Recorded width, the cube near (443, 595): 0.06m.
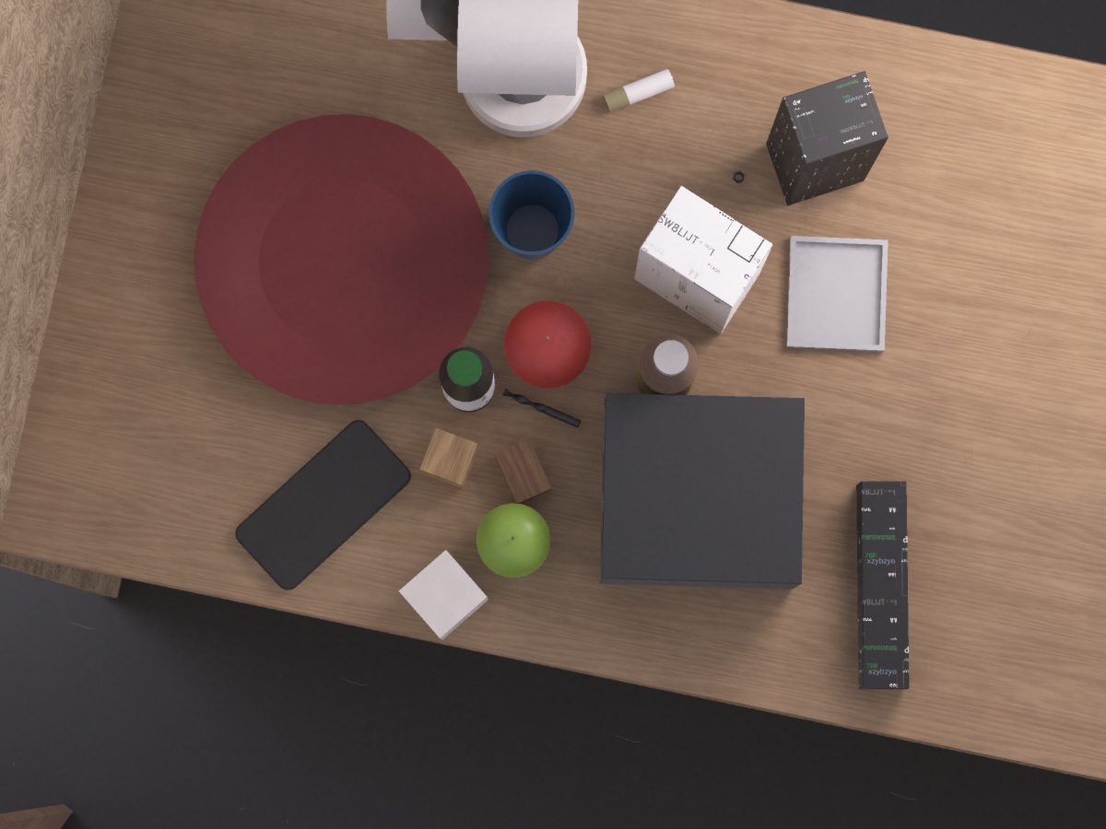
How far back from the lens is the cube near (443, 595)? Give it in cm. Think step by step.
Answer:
True size = 6.0 cm (as stated)
Endpoints: (420, 615), (466, 575)
Apparent size = sqrt((466 - 420)^2 + (615 - 575)^2) = 61 px
Focal length ≈ 2890 px
Depth = focal length * true size / apparent size = 2890 * 6.0 / 61 = 284.3 cm
